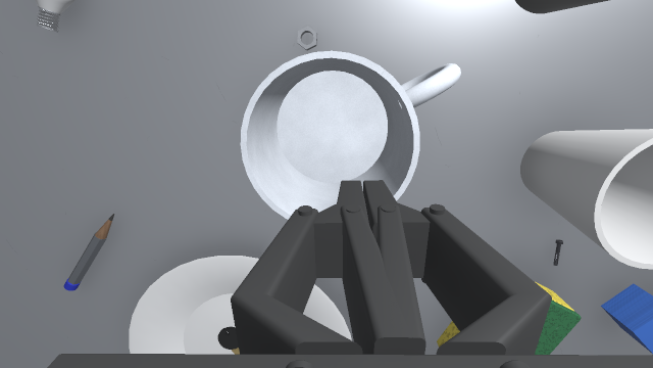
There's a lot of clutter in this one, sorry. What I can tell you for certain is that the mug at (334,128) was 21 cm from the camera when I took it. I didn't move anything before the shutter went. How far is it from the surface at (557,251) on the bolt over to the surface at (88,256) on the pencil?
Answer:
Roughly 34.2 cm.
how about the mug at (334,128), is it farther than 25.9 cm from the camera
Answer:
No.
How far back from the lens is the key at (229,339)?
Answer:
Roughly 25.5 cm.
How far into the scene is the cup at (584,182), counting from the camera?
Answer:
Roughly 15.1 cm.
